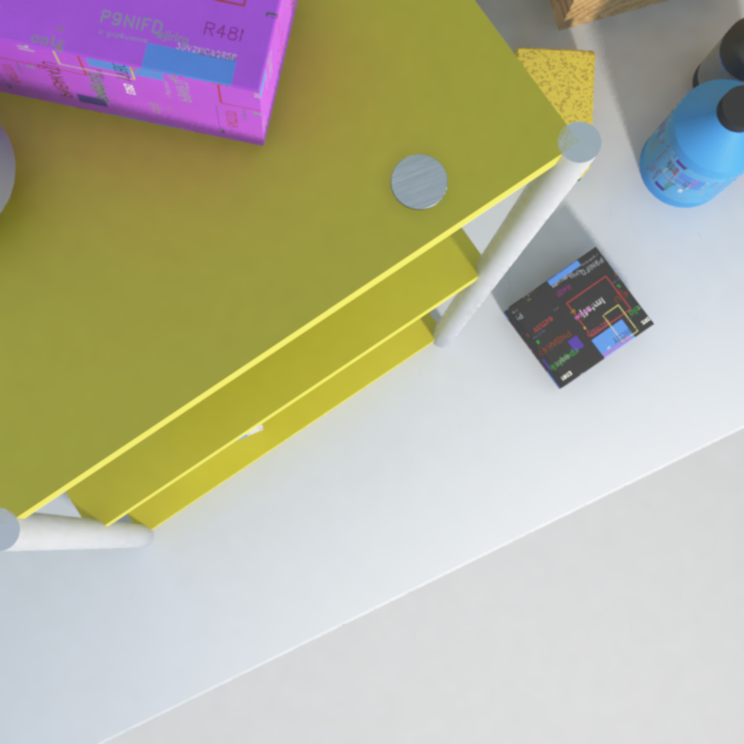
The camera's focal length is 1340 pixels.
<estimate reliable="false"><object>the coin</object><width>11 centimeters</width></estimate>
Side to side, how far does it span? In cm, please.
~2.3 cm
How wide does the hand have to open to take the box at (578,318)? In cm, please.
~8.7 cm
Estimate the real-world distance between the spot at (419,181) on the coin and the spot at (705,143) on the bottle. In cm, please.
~49.3 cm
